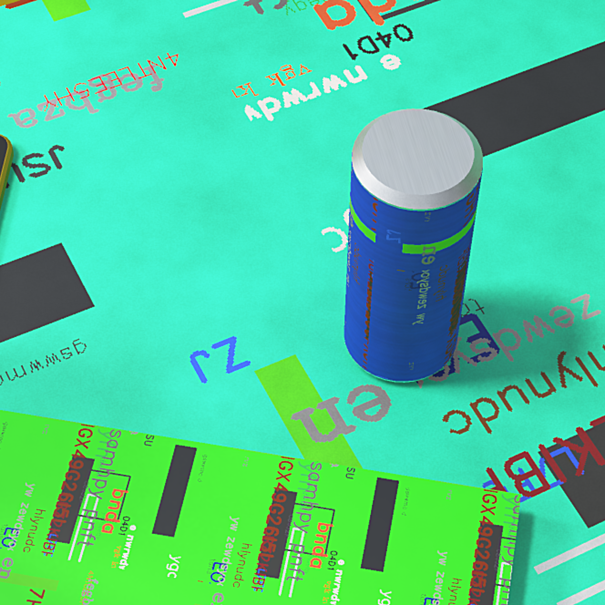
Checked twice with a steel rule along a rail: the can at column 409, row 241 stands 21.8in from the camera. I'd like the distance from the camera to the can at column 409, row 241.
From what you told me, 21.8in.

